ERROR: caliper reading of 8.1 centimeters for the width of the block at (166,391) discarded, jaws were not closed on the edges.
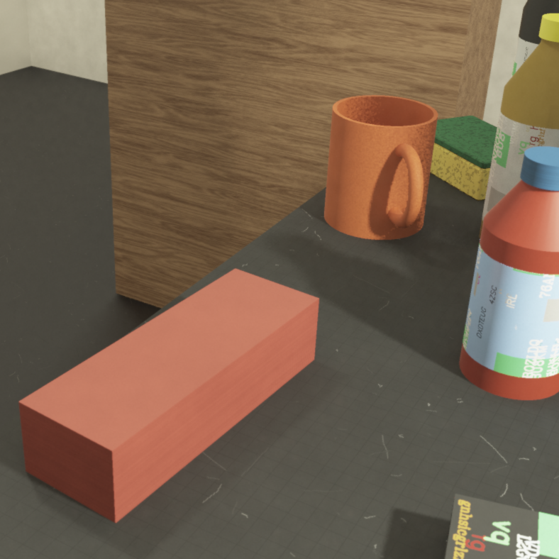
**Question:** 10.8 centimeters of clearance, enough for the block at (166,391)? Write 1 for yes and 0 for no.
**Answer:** 1

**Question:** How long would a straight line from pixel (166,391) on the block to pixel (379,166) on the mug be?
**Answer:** 29.5 centimeters

